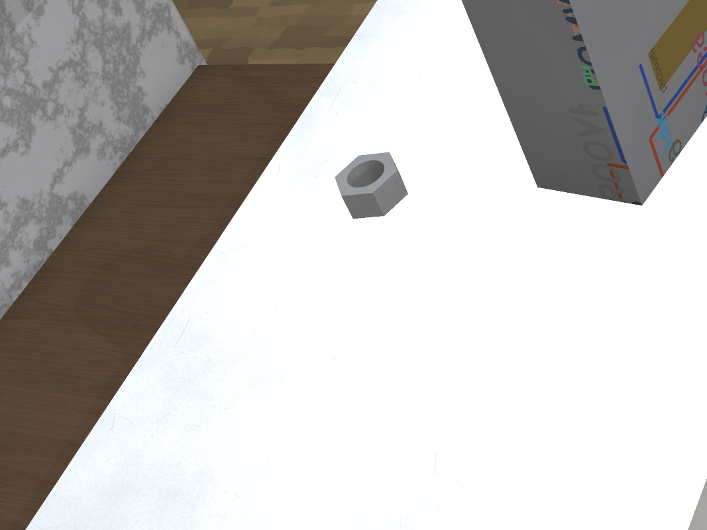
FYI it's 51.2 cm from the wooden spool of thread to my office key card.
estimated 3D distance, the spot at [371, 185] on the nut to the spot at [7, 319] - 113.4 cm
